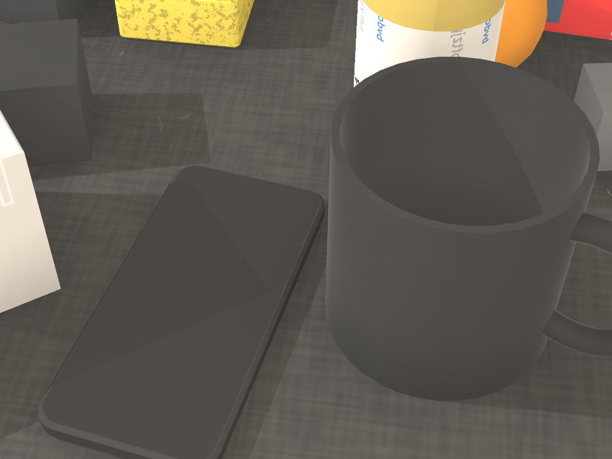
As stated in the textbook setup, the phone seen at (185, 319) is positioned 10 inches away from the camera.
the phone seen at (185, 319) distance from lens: 10 inches.
